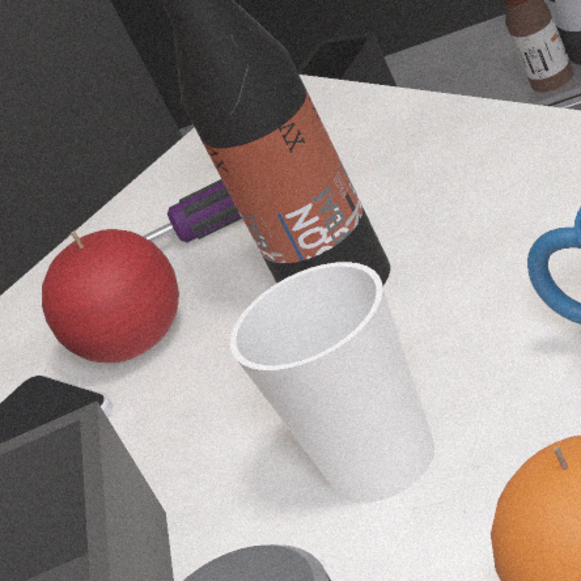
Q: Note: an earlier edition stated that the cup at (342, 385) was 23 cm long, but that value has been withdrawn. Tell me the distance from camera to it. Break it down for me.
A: Physical size ≈ 11.1 cm
Endpoints: (280, 281), (423, 472)
Size in the image = sqrt((423 - 280)^2 + (472 - 281)^2) = 239 px
Focal length ≈ 1990 px
Distance from the camera = focal length * physical size / size in the image = 1990 * 11.1 / 239 = 92.4 cm
